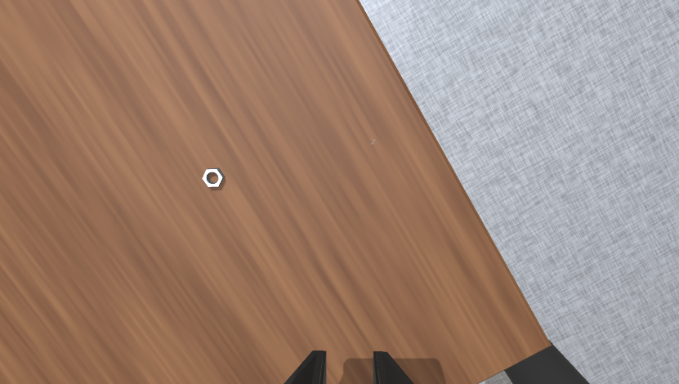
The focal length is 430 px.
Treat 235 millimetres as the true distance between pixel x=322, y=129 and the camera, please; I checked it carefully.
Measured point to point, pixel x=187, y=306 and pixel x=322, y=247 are 88 millimetres apart.
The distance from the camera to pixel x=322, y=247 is 247 millimetres.
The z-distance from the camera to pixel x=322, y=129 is 235 millimetres.
